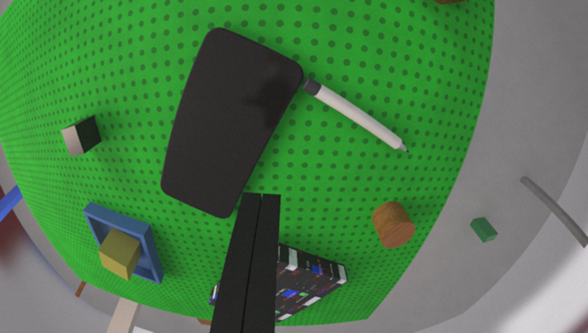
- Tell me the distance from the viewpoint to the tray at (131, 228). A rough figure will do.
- I'd estimate 20 centimetres.
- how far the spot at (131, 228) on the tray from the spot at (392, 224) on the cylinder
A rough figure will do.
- Around 28 centimetres.
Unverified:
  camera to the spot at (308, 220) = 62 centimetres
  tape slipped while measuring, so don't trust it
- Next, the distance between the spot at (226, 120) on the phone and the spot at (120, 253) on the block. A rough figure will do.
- Straight line: 22 centimetres.
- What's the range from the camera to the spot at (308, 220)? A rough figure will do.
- The camera is 21 centimetres from the spot at (308, 220).
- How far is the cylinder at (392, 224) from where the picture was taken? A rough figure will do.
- 18 centimetres from the camera.
